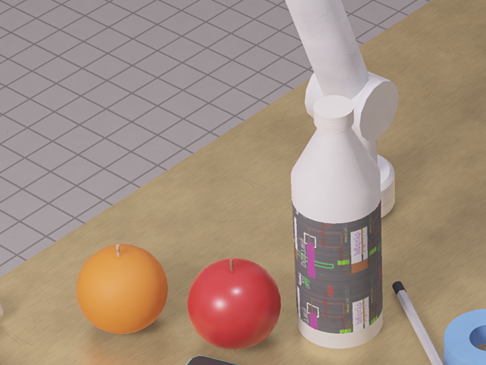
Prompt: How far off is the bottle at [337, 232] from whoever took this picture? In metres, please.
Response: around 1.69 m

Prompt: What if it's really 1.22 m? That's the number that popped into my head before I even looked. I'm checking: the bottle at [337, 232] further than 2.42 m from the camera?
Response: nope

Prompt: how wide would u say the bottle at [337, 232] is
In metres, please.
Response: around 0.07 m

